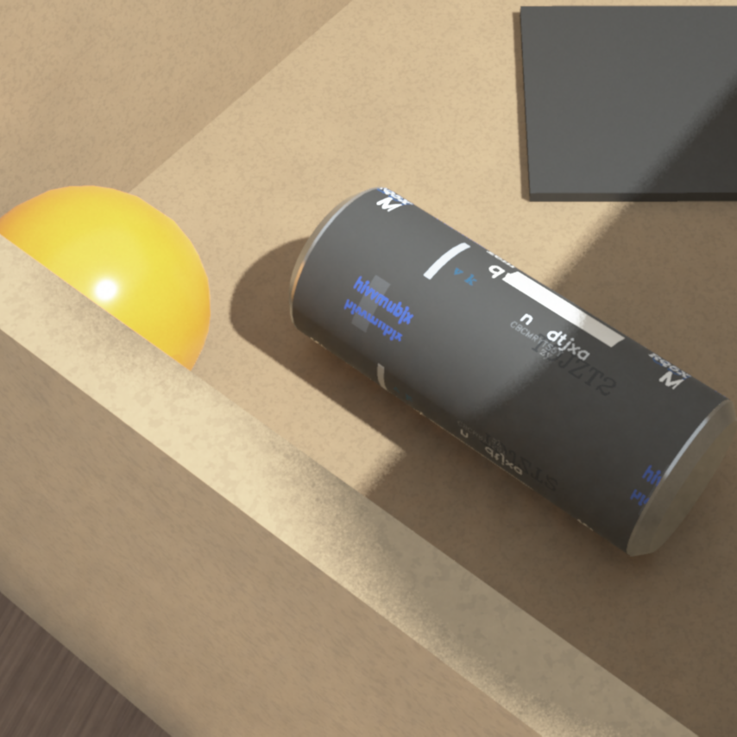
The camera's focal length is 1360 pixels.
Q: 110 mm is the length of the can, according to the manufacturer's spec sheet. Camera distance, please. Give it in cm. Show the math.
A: Physical span ≈ 11.0 cm (given)
Endpoints: (313, 233), (701, 492)
Apparent span = √((701 − 313)² + (492 − 233)²) = 467 px
Depth = focal length × physical span / apparent span = 1360 × 11.0 / 467 = 32.0 cm
